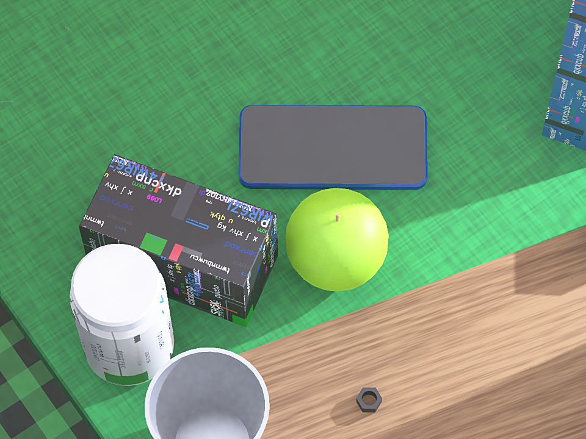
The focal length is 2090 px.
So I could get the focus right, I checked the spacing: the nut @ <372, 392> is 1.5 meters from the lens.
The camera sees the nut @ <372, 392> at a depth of 1.5 meters.
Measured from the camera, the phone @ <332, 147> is 1.58 meters away.
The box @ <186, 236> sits 1.47 meters from the camera.
